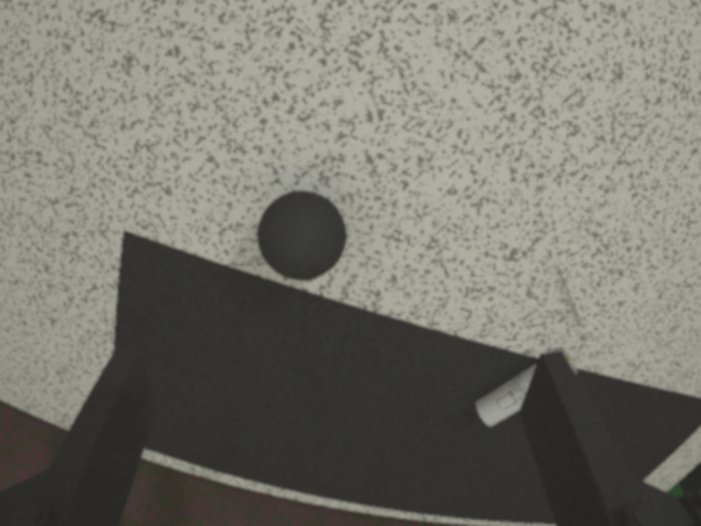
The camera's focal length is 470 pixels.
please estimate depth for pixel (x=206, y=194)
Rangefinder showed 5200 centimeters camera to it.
Roughly 23.7 centimeters. The 5200 centimeters figure must have the wrong number or unit.
